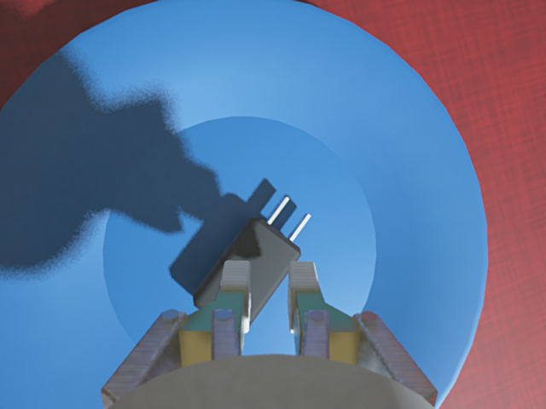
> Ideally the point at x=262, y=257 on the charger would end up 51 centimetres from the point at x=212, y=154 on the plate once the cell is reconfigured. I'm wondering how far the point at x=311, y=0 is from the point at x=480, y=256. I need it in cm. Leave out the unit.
14.9
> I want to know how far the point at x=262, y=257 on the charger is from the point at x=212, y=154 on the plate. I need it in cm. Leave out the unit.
5.3
